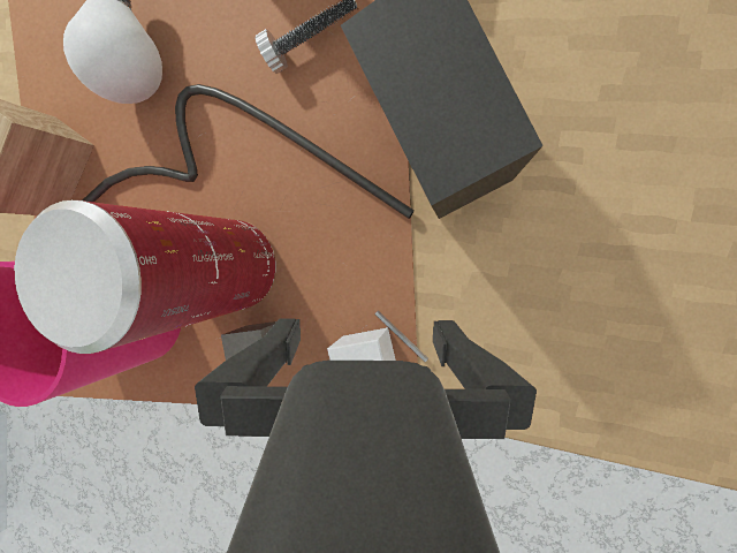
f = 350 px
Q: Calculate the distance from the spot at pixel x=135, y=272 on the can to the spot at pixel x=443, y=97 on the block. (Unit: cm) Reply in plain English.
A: It's about 14.6 cm.
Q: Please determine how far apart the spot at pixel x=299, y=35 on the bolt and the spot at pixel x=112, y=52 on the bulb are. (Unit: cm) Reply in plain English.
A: Estimated: 11.8 cm.
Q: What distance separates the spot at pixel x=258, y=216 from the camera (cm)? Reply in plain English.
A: Somewhere near 25.9 cm.
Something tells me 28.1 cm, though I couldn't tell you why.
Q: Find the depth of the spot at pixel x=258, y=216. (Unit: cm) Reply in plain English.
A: Estimated at 25.9 cm.
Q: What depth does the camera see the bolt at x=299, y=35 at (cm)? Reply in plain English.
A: 22.6 cm or so.
